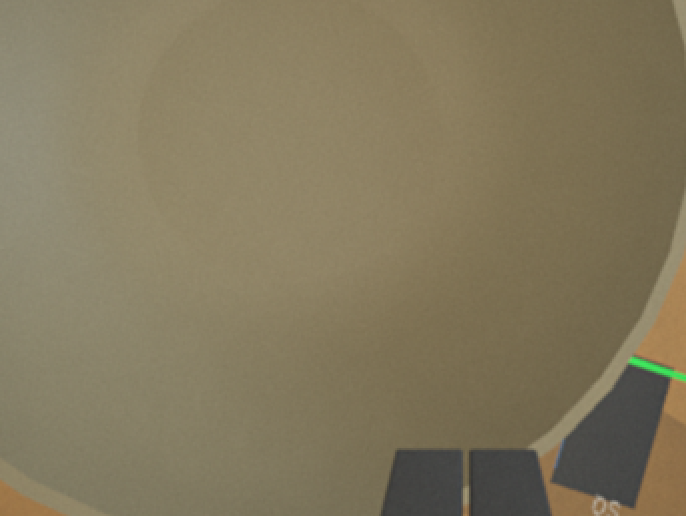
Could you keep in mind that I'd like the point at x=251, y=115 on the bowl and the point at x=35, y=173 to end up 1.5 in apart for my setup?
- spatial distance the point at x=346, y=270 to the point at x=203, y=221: 1.4 in
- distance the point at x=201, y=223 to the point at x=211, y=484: 2.4 in
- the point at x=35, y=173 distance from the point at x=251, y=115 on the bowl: 2 in
